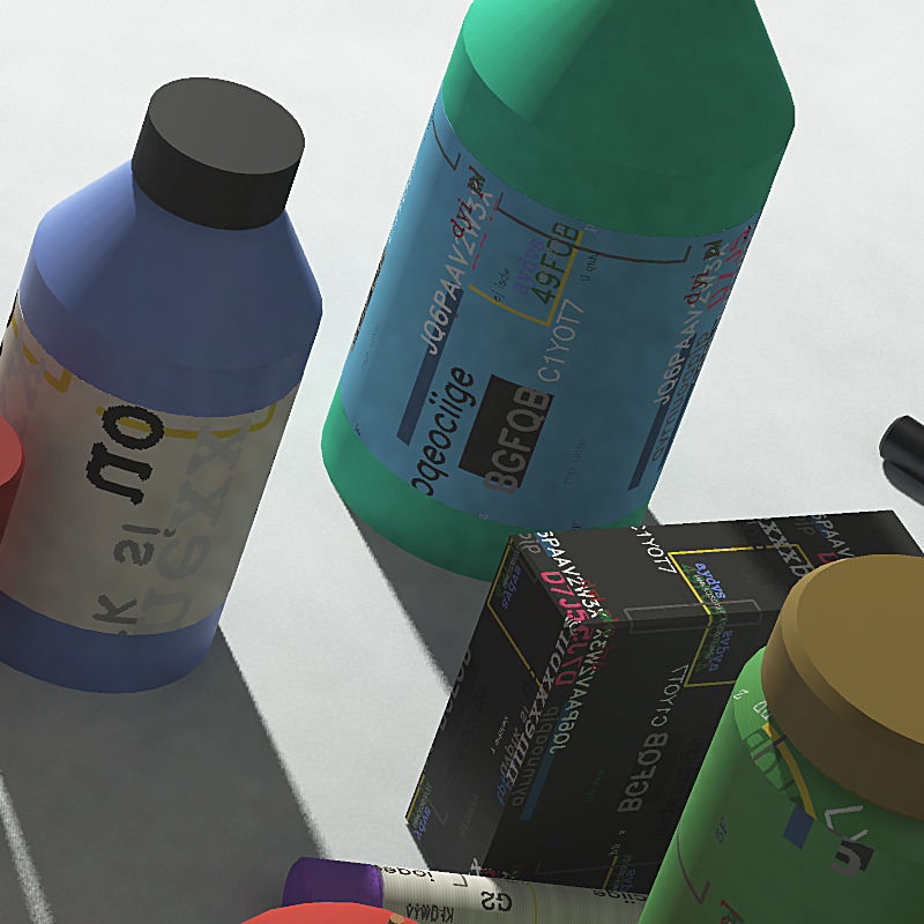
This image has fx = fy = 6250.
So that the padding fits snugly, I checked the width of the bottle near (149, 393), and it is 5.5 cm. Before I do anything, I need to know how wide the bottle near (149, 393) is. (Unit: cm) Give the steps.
Actual size: about 5.5 cm (given)
No estimate is needed, so the answer is 5.5 cm.
